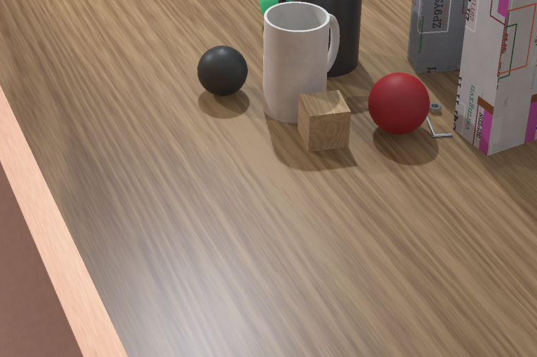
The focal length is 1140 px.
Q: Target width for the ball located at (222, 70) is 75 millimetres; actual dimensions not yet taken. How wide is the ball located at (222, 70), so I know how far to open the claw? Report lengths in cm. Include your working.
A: Distance ≈ 126.6 cm
Endpoints: (197, 70), (247, 70)
Size in pixels = 247 − 197 = 50 px
Actual size = distance × size in pixels ÷ focal length = 126.6 × 50 ÷ 1140 = 5.6 cm
